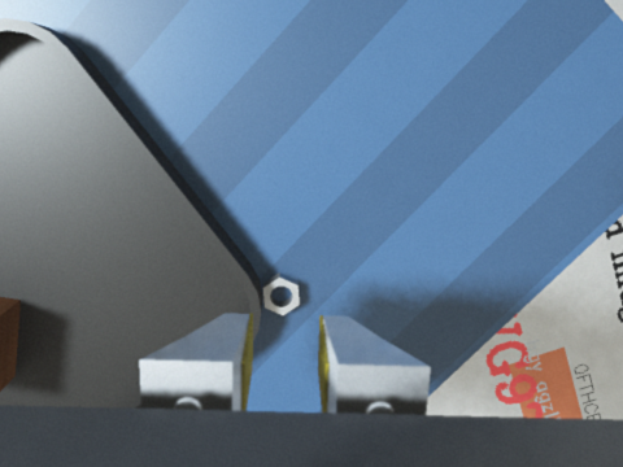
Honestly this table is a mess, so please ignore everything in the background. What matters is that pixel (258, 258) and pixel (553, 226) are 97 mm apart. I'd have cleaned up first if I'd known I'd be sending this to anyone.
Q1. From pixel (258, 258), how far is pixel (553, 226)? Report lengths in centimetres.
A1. 9.7 centimeters

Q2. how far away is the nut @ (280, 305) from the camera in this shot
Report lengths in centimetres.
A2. 19.7 centimeters

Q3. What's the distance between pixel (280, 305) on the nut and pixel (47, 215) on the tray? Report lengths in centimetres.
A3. 8 centimeters

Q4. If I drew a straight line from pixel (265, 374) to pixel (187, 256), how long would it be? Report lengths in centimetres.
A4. 4.9 centimeters

